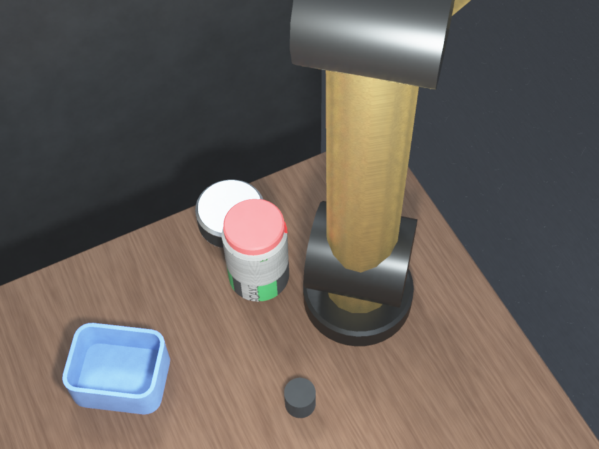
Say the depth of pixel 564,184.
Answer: I'd estimate 193 cm.
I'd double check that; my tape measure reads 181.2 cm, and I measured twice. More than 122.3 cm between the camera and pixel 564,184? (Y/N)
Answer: Y
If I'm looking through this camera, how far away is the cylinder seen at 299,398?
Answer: The depth is 93.7 cm.
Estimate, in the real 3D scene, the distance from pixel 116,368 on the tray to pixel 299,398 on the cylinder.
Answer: It comes to 20.3 cm.
